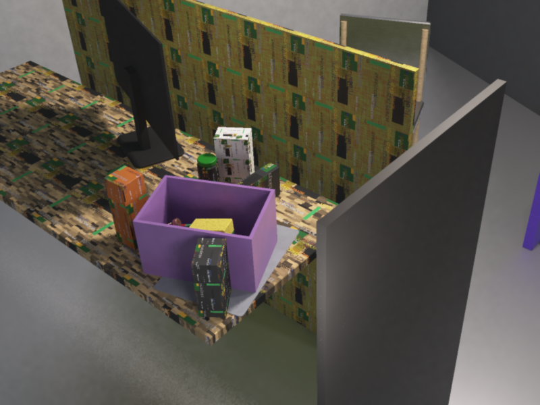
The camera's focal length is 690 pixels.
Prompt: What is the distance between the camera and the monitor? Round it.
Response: roughly 2.1m

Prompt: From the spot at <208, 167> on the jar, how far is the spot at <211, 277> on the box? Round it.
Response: roughly 0.5m

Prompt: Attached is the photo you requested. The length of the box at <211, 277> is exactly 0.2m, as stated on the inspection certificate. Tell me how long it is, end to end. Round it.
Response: 0.2m

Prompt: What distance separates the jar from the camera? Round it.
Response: roughly 2.1m

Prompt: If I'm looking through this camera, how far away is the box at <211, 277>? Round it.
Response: roughly 1.6m

